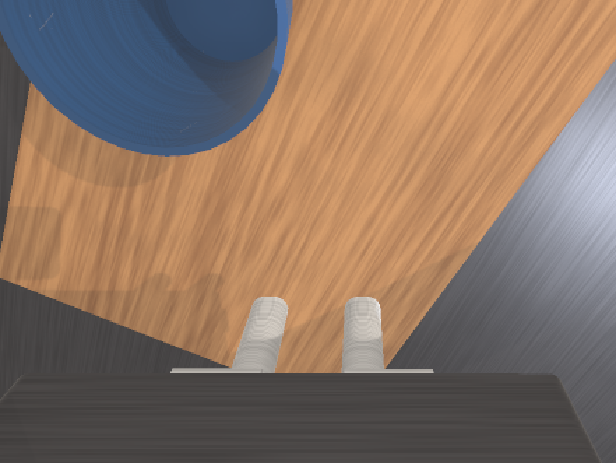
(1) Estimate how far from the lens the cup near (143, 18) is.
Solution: 21.7 cm.
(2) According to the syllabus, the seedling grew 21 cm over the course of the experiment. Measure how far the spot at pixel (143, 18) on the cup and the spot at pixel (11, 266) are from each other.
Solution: 18.9 cm.
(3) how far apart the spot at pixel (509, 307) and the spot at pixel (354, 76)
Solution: 16.9 cm.
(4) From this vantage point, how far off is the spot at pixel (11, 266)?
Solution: 32.3 cm.
